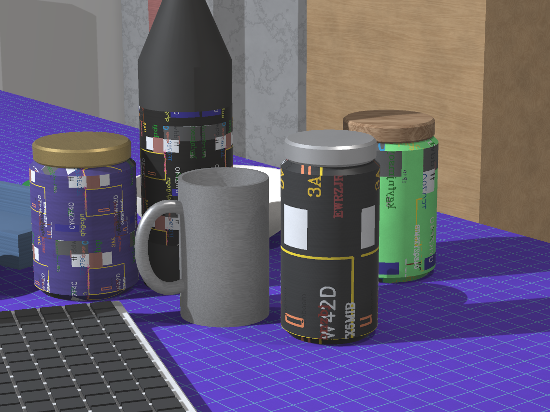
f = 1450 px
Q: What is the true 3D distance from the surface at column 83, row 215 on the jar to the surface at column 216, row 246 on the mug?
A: 12.3 cm
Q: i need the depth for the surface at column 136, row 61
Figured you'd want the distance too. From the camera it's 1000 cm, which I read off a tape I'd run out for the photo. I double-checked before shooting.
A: 1000 cm
